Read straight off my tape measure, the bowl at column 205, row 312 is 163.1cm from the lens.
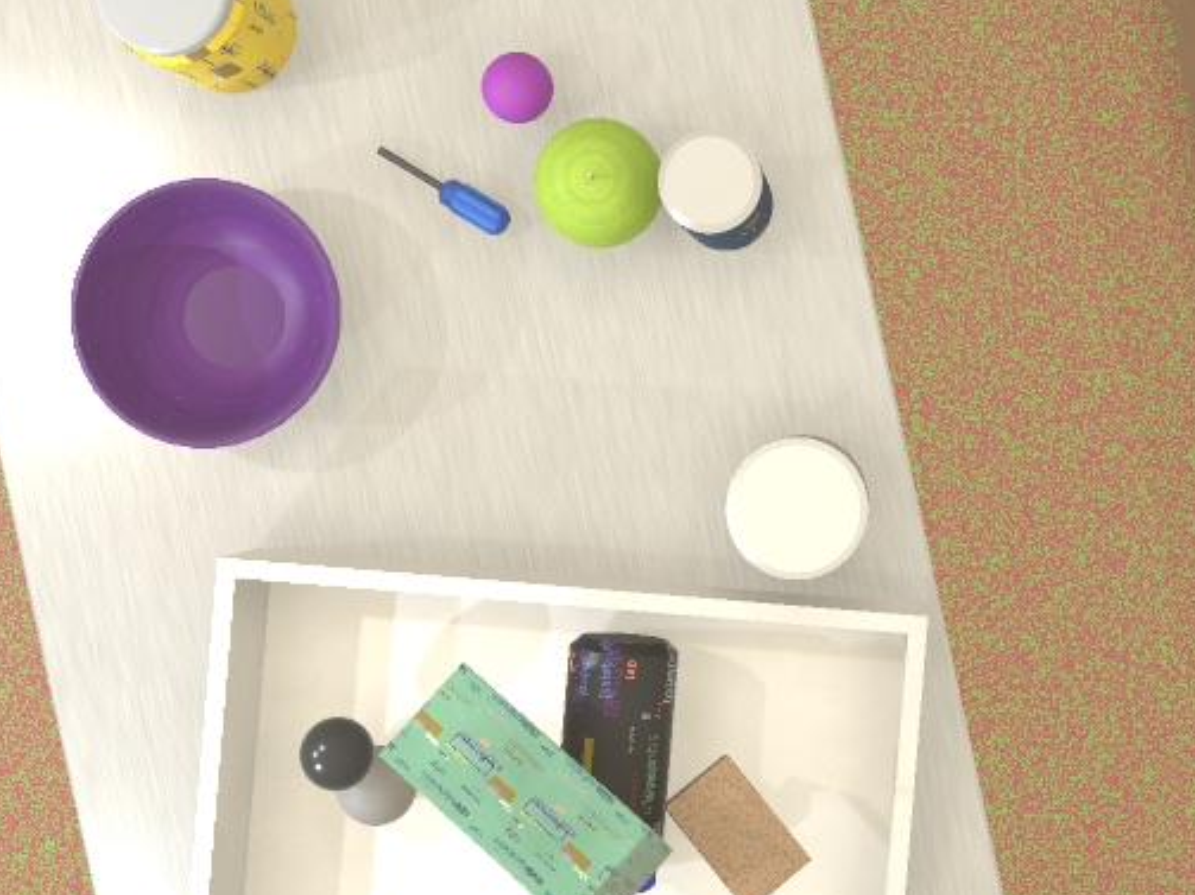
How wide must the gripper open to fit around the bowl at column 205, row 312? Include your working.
Depth ≈ 163.1 cm (as stated)
Endpoints: (109, 218), (299, 408)
Size in the image = sqrt((299 - 109)^2 + (408 - 218)^2) = 269 px
Focal length ≈ 2200 px
Physical size = depth * size in the image / focal length = 163.1 * 269 / 2200 = 19.9 cm
